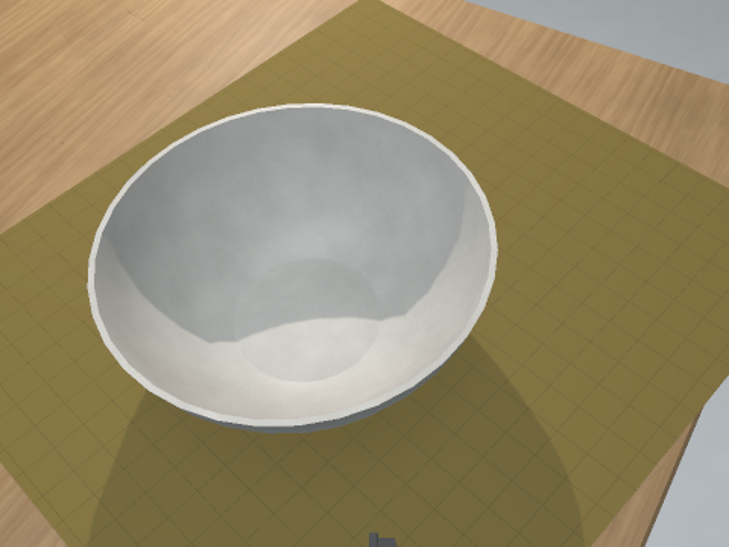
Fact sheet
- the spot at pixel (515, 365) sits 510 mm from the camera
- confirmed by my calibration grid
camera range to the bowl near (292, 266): 560 mm
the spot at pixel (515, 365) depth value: 510 mm
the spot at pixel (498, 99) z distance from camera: 657 mm
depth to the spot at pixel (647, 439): 476 mm
